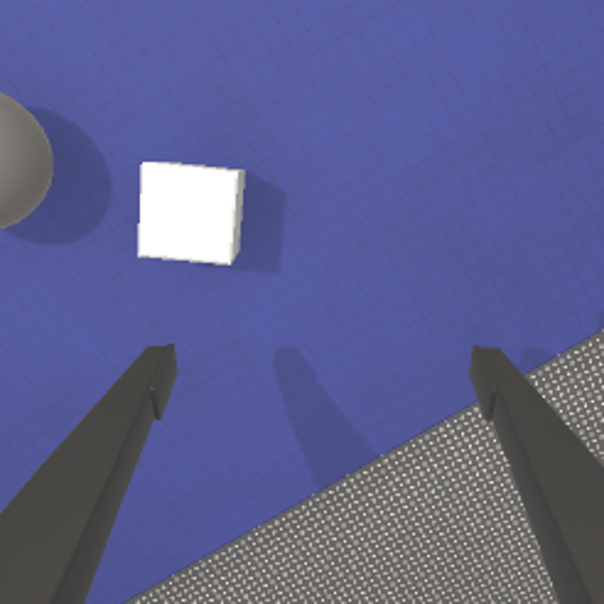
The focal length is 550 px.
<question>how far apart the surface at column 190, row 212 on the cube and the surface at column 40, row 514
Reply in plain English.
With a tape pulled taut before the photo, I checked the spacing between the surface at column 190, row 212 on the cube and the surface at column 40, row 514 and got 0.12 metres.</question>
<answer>According to the information above, 0.12 metres.</answer>
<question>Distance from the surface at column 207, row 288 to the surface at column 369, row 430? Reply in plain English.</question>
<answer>I get 0.107 metres.</answer>
